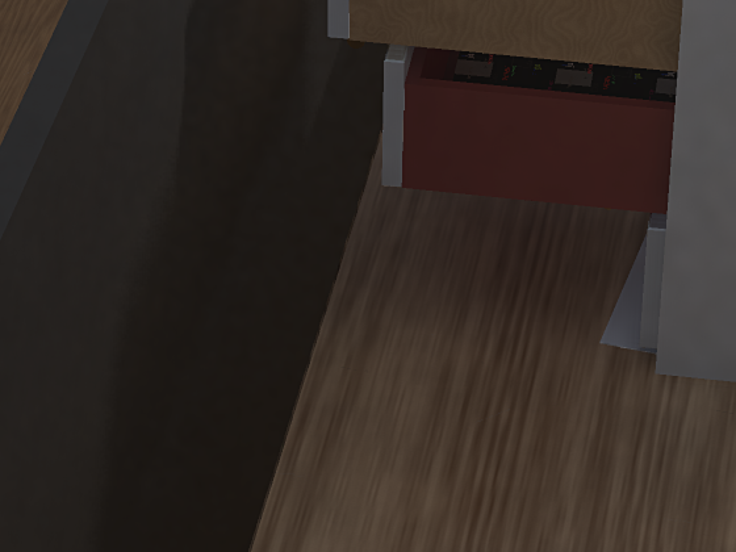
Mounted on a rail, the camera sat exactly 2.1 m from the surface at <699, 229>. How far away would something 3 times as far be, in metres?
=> 6.3 m
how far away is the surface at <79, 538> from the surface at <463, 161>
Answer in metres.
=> 0.36 m
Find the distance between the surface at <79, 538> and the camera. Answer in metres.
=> 1.91 m
